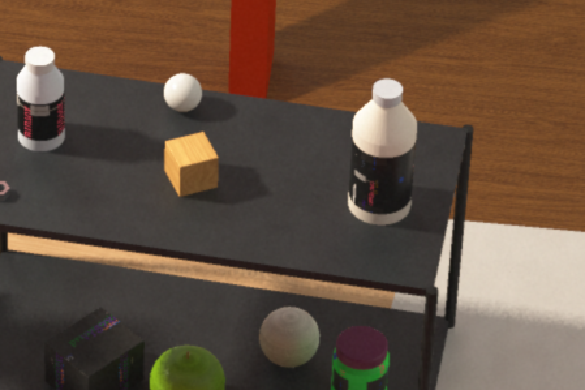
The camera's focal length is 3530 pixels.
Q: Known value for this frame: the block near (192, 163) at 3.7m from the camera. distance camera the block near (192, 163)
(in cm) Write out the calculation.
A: Depth = 370.0 cm (from the question)
There's nothing to calculate: the depth is 370.0 cm.
